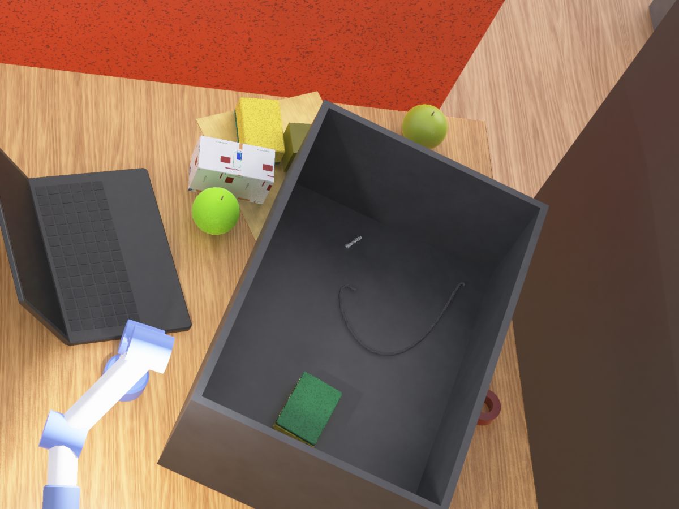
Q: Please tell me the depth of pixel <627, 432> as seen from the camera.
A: 3.16 m or so.
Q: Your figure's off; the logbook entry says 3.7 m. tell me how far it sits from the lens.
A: The depth is 3.7 m.
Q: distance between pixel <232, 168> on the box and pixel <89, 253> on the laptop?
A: It comes to 0.32 m.
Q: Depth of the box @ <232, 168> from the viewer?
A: Depth: 3.59 m.
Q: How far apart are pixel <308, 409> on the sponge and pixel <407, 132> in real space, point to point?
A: I get 0.69 m.
